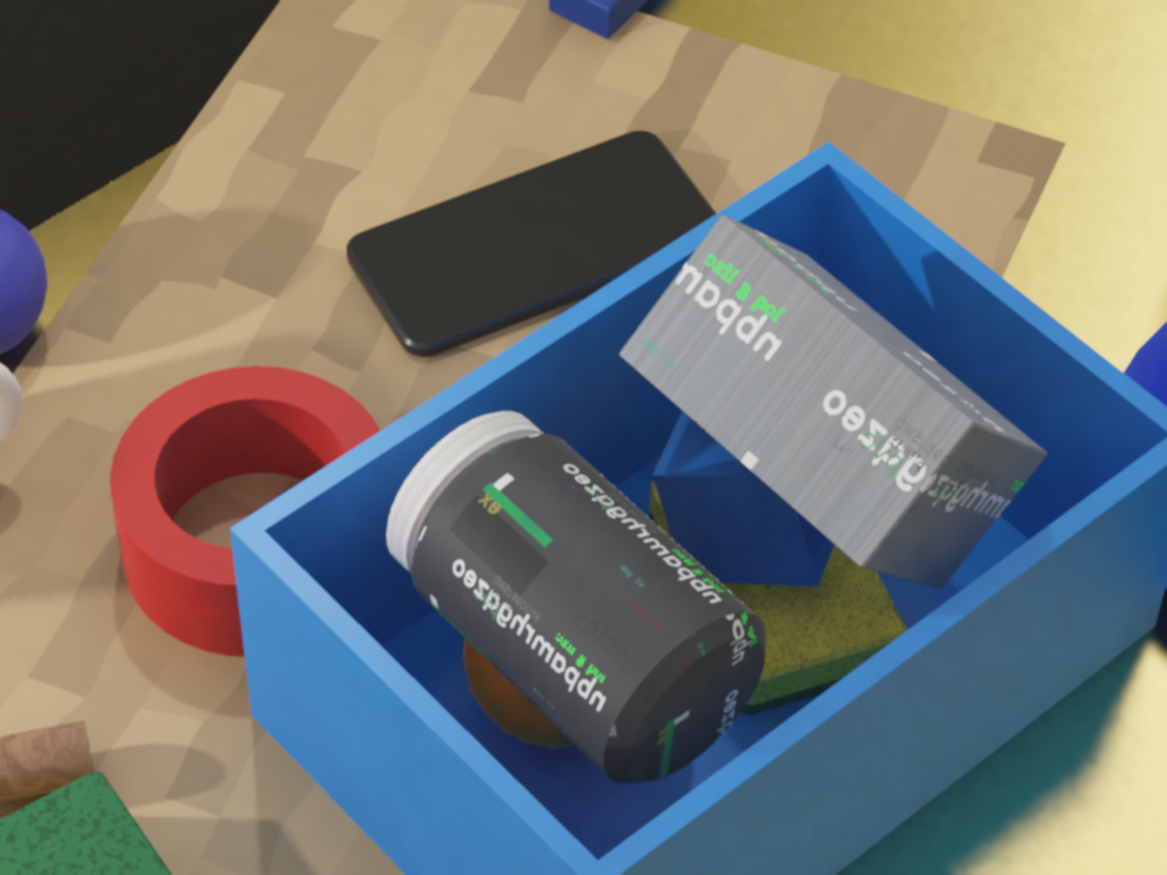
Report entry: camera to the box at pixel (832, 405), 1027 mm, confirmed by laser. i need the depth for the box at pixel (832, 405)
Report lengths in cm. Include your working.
Depth: about 102.7 cm (your figure)
No estimate is needed, so the answer is 102.7 cm.
